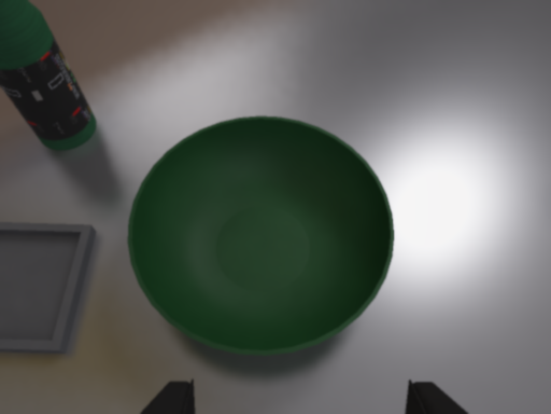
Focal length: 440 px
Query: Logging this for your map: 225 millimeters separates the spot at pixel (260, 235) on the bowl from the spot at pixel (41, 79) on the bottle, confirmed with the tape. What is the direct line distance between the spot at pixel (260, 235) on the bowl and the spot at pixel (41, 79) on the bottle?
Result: 225 millimeters
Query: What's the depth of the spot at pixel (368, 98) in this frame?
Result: It's 476 millimeters away.
